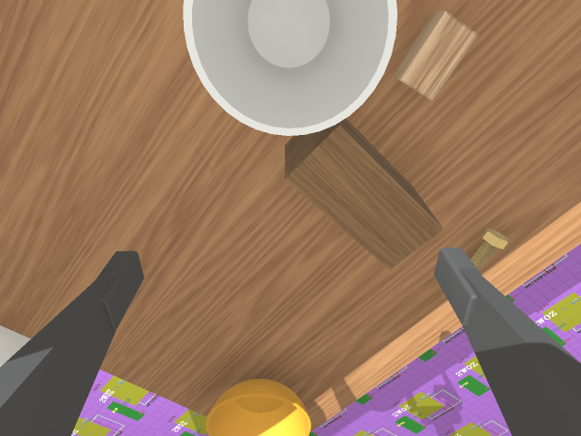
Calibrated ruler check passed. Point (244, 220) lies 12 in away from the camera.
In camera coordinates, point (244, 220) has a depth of 12 in.
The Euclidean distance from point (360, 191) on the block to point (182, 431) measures 85.8 in.
